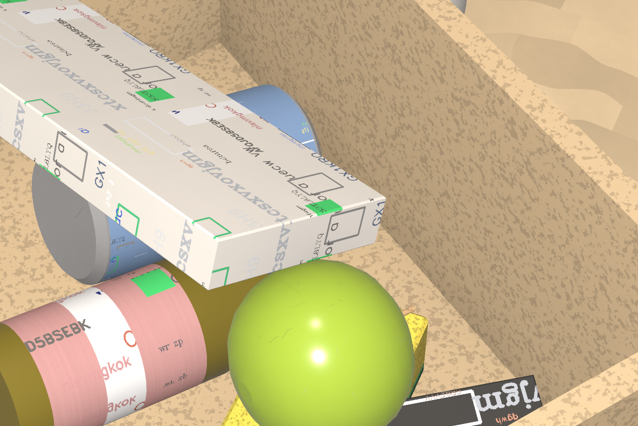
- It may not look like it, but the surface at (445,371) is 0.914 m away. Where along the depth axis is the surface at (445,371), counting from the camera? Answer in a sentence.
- The distance between the lens and the surface at (445,371) is 0.914 m.
